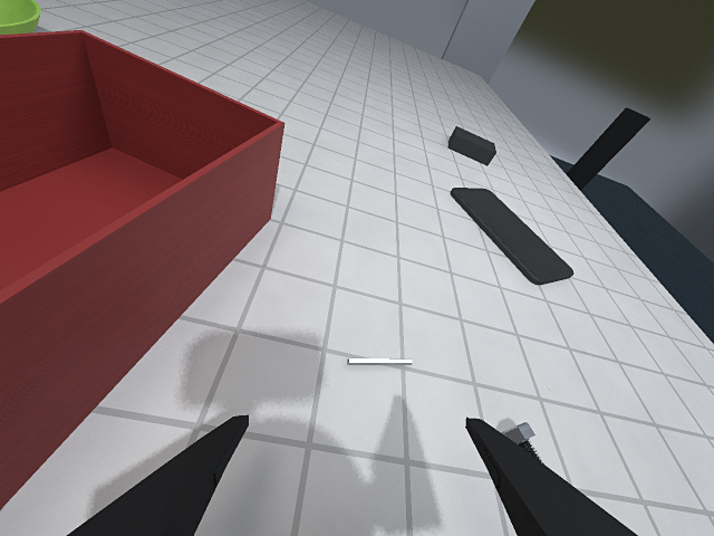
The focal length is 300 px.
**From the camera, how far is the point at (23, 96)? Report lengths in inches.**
approximately 7 inches

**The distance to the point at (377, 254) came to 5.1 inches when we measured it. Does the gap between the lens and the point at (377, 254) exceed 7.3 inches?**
no

